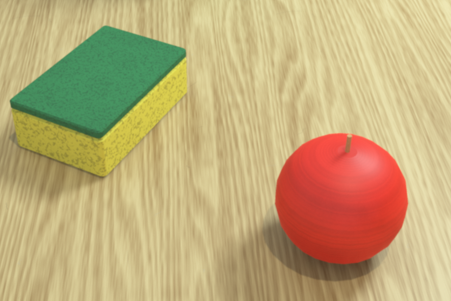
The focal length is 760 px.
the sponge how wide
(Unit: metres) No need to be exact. 0.08 m
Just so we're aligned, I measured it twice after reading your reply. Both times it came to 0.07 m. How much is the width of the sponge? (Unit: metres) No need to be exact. 0.07 m
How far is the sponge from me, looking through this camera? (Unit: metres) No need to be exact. 0.44 m
